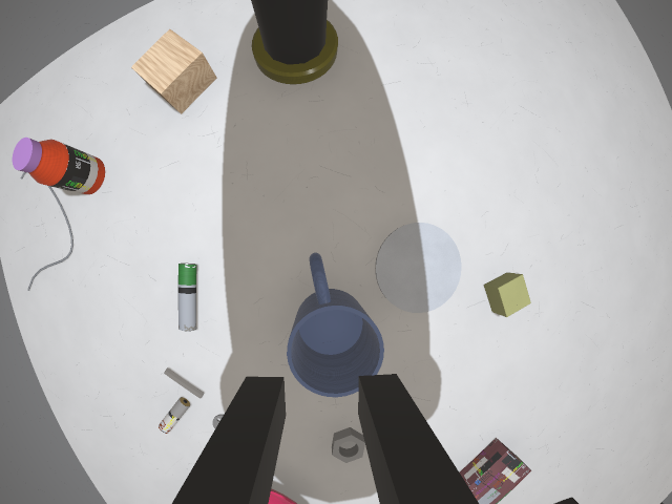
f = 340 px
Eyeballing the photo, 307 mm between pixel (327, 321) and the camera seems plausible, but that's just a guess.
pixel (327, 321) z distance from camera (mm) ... 321
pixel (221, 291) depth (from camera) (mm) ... 319
